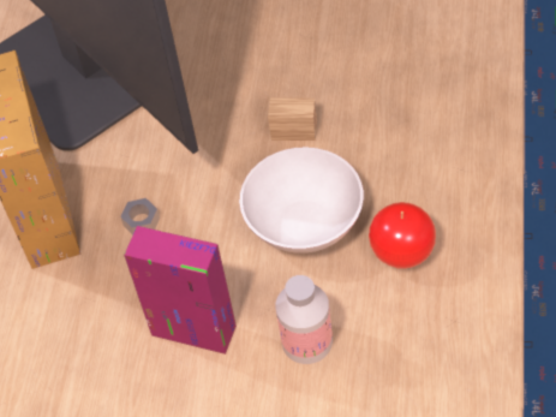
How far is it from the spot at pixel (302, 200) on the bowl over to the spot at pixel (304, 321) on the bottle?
0.23 m
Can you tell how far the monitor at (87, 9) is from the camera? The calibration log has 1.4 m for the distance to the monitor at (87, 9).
1.4 m
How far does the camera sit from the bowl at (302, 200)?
1.48 m
